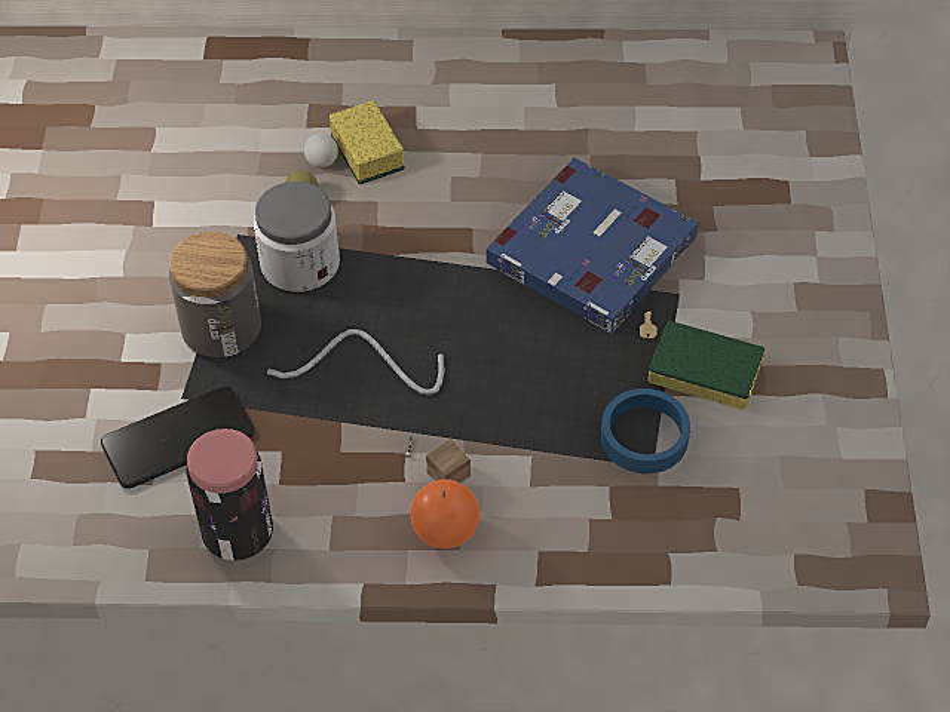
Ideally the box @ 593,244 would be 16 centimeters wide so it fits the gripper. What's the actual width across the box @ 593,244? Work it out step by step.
Distance from the camera ≈ 205.6 cm
Edge pixels: (527, 206), (658, 279)
Size in pixels = √((658 − 527)² + (279 − 206)²) = 150 px
Focal length ≈ 1830 px
Physical size = distance from the camera × size in pixels / focal length = 205.6 × 150 / 1830 = 16.9 cm
